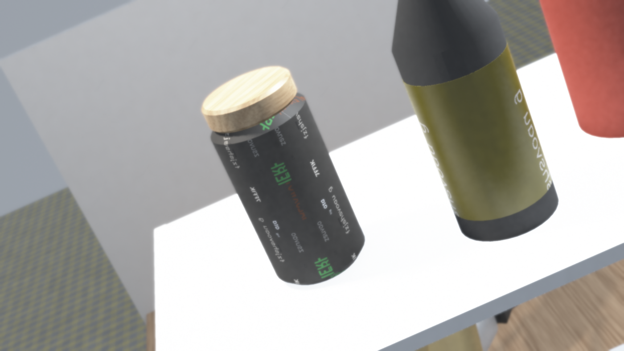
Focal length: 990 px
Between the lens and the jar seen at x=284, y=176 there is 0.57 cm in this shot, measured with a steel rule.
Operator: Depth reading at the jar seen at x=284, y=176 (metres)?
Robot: I think there's been a mix-up: it looks like 0.57 m, not 0.57 cm.
